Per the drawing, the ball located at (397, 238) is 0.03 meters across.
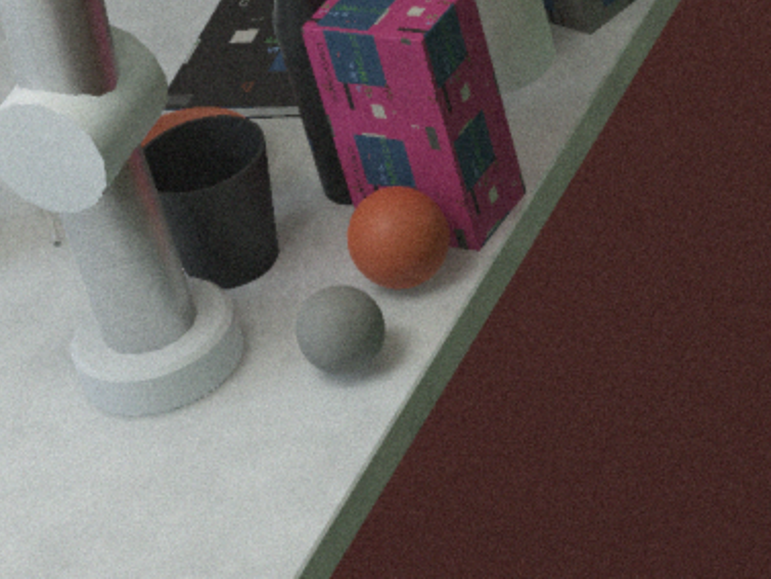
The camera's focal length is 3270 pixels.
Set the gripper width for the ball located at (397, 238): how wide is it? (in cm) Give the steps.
Physical size ≈ 3.0 cm (your figure)
Answer: 3.0 cm
